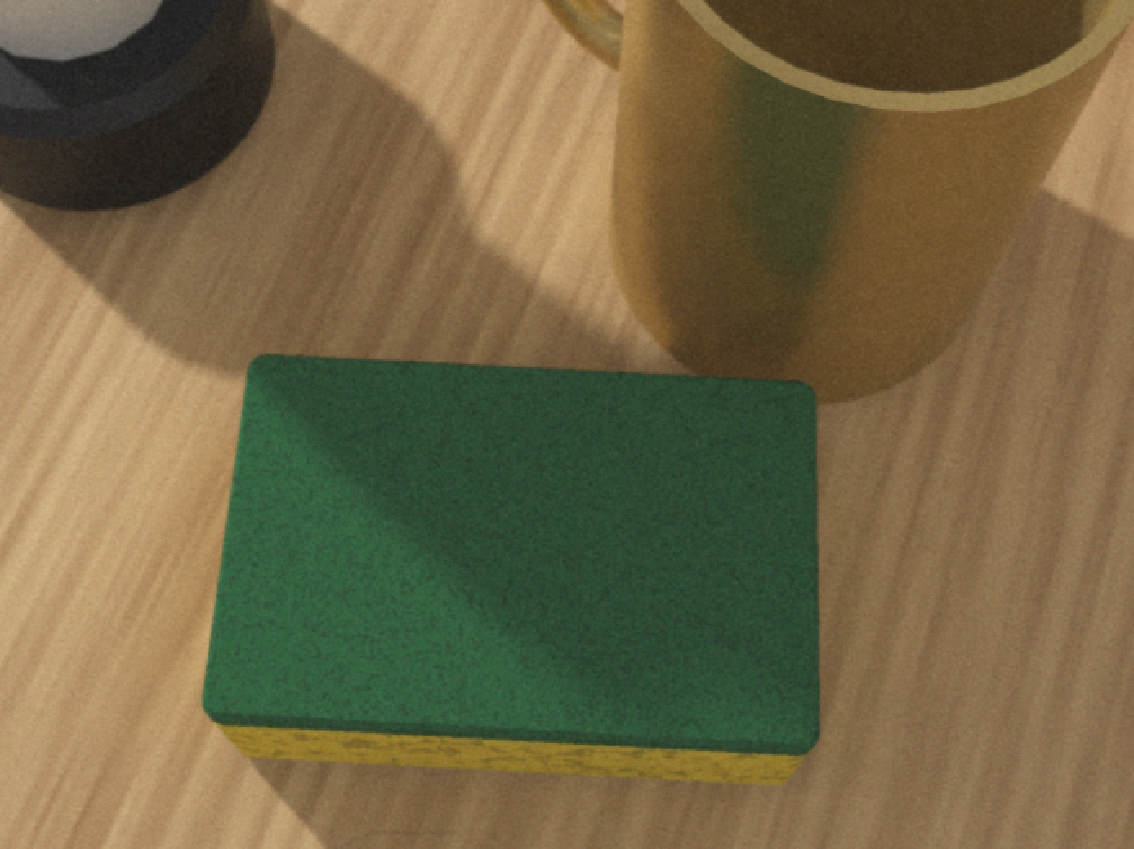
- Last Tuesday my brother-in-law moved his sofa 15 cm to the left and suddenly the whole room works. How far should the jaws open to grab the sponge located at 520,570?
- 6.9 cm
